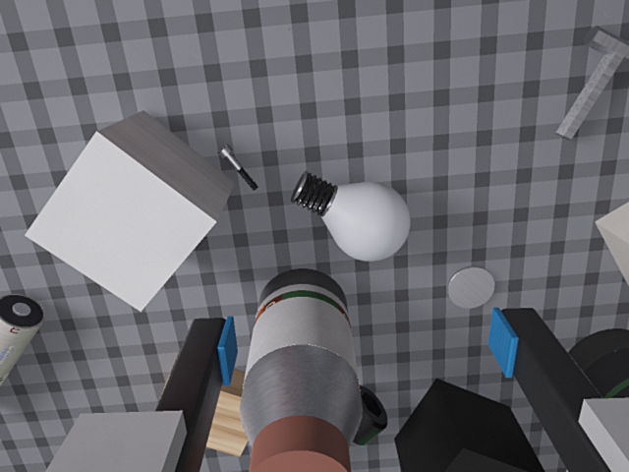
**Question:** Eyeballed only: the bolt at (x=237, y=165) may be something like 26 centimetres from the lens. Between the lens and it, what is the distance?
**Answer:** Around 19.3 centimetres.

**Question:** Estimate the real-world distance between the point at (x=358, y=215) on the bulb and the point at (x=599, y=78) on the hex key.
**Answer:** It comes to 10.6 centimetres.

